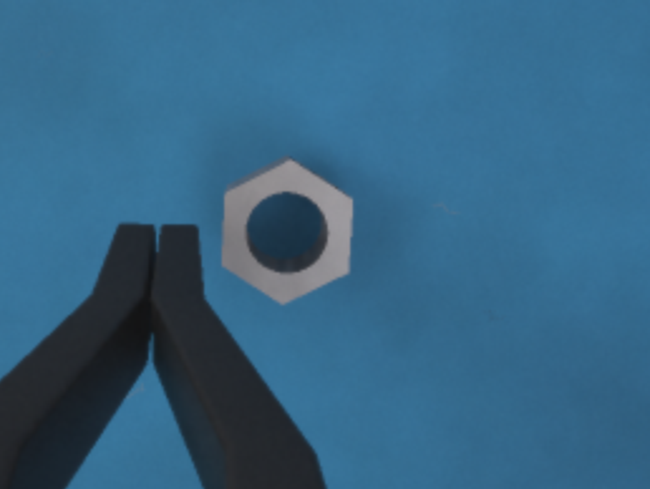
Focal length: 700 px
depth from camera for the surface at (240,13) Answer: It's about 181 millimetres away.
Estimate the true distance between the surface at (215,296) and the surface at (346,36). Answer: Straight line: 80 millimetres.
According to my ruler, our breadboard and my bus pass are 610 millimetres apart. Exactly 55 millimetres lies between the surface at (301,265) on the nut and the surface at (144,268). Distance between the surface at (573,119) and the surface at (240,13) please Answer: It comes to 93 millimetres.
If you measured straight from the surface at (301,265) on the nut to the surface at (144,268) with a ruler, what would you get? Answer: 55 millimetres, as you mentioned.
